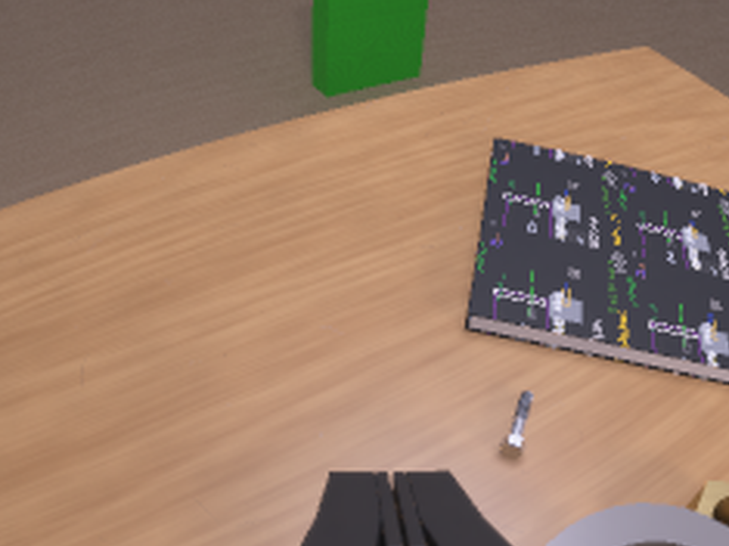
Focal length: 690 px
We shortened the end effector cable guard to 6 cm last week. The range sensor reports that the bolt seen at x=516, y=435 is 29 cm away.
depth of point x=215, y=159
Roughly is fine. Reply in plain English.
That's 45 cm.
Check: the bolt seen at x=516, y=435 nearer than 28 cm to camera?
no
